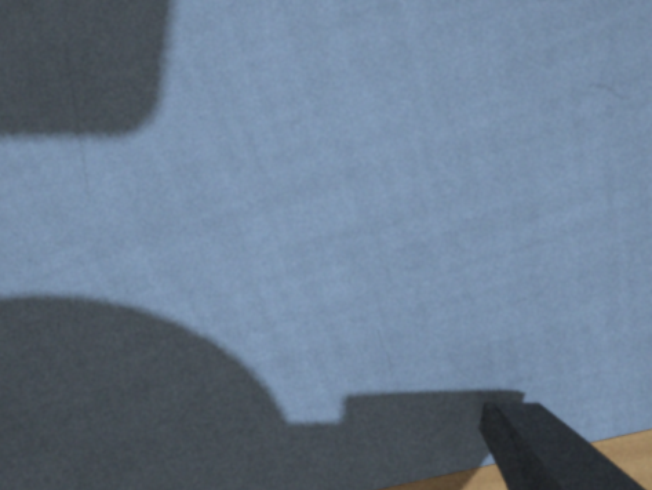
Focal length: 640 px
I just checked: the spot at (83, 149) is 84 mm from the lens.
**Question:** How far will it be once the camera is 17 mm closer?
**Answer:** 67 mm

